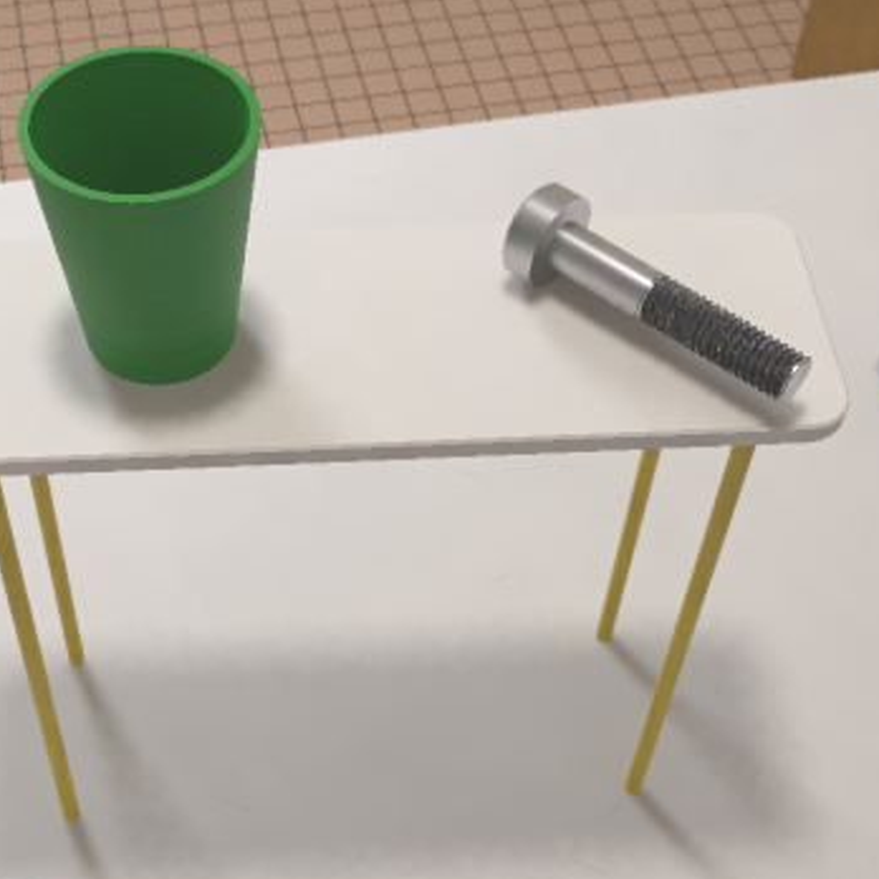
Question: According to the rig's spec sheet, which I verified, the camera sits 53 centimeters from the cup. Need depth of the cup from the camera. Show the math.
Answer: Distance ≈ 53.0 cm (given)
Answer: 53.0 cm
